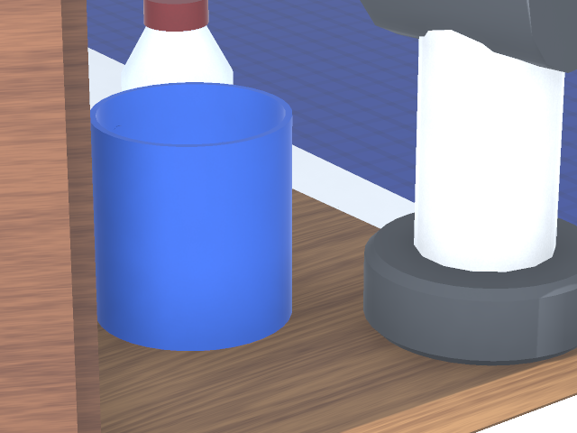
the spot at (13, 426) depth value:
74.6 centimeters
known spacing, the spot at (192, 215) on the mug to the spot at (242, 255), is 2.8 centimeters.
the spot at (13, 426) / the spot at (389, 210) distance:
33.3 centimeters
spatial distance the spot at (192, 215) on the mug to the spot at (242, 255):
2.8 centimeters
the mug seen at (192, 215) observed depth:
82.7 centimeters
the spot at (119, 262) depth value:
84.7 centimeters
